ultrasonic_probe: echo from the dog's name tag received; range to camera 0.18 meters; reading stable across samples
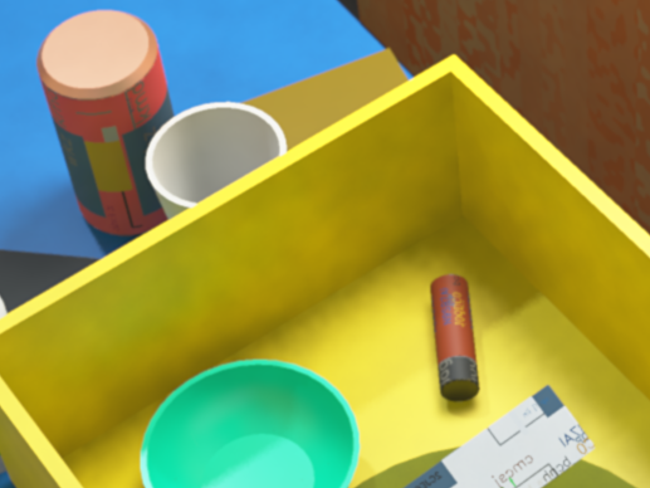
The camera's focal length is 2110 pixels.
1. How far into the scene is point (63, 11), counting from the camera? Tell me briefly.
Estimated at 1.331 meters.
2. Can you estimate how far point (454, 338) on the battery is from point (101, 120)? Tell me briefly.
Estimated: 0.222 meters.
